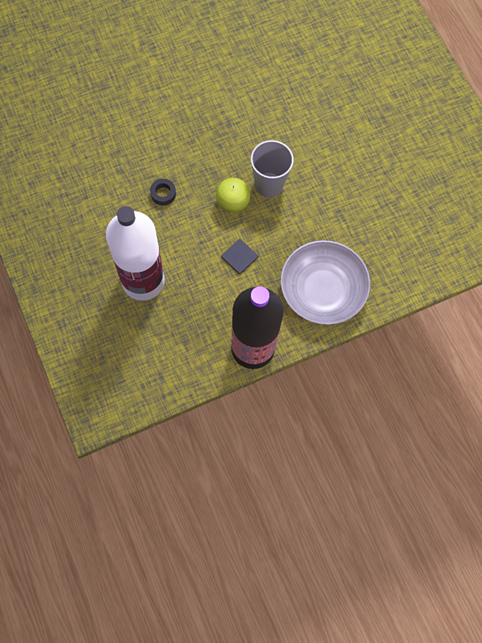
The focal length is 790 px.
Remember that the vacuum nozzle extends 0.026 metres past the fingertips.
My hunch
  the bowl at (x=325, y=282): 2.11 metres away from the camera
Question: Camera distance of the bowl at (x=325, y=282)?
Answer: approximately 1.63 metres

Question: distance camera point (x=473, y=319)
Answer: approximately 2.47 metres

